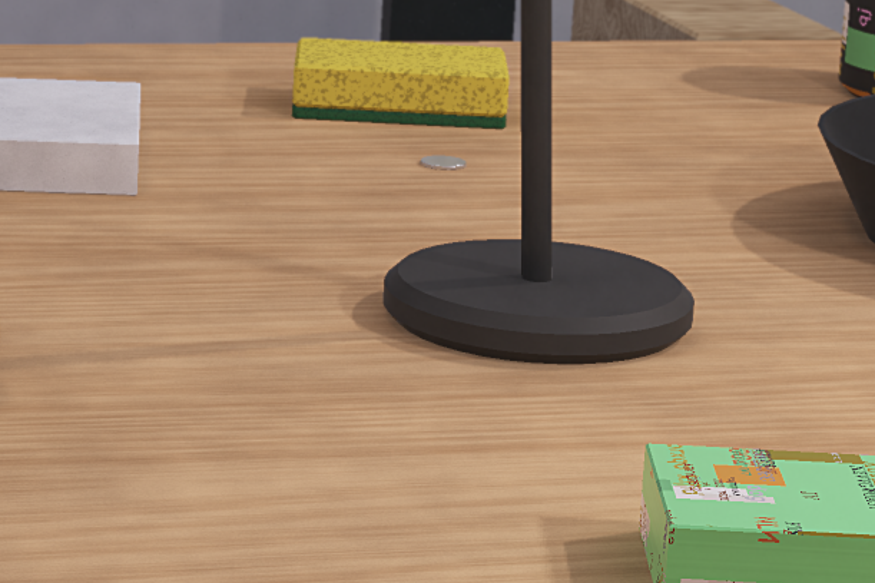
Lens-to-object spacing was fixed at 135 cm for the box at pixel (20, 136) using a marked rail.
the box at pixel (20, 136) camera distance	135 cm
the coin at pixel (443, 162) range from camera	143 cm
